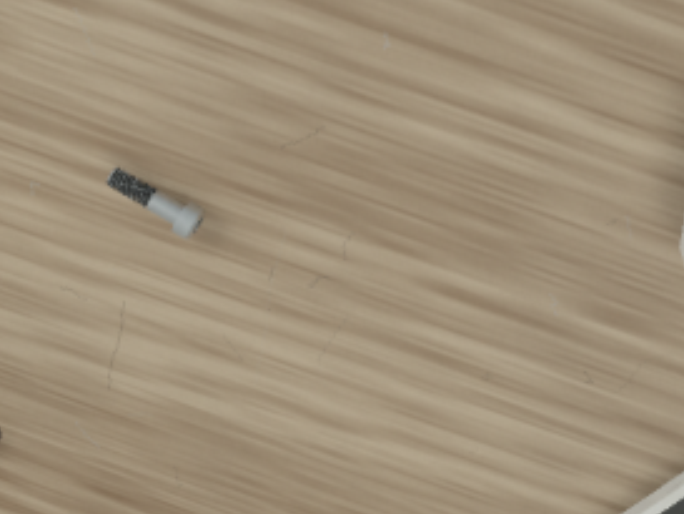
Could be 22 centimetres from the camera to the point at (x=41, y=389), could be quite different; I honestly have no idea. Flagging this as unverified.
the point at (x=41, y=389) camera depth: 27.7 centimetres.
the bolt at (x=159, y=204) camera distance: 23.5 centimetres.
